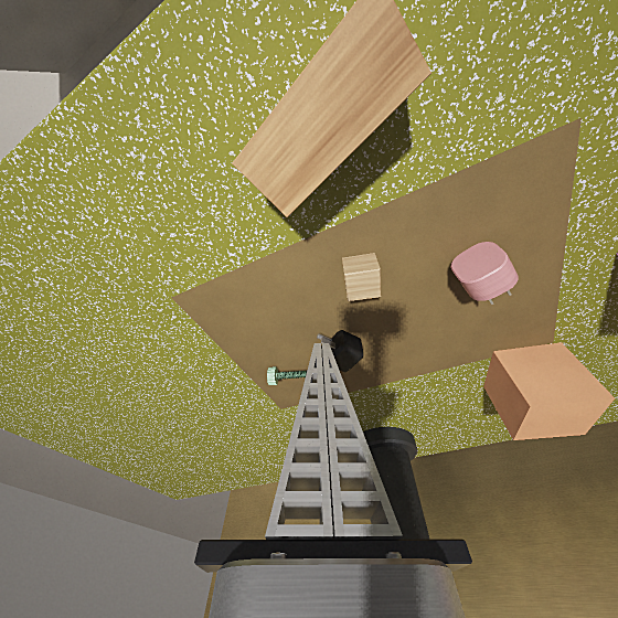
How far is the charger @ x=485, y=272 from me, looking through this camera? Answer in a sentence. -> The distance between the lens and the charger @ x=485, y=272 is 18.2 centimetres.
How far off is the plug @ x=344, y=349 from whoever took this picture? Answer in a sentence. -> The plug @ x=344, y=349 is at a depth of 24.3 centimetres.
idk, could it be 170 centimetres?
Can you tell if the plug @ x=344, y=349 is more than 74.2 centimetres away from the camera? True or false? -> false
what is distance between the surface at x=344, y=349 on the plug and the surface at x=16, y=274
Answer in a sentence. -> A string stretched from the surface at x=344, y=349 on the plug to the surface at x=16, y=274 would measure 28.7 centimetres.
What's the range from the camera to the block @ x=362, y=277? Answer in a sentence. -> The scene depth at the block @ x=362, y=277 is 19.4 centimetres.
